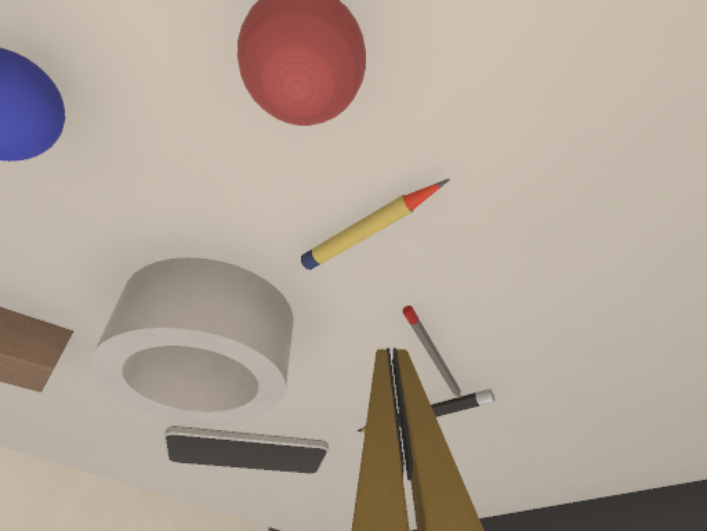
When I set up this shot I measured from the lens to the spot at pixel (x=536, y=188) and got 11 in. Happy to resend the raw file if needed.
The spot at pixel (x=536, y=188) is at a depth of 11 in.
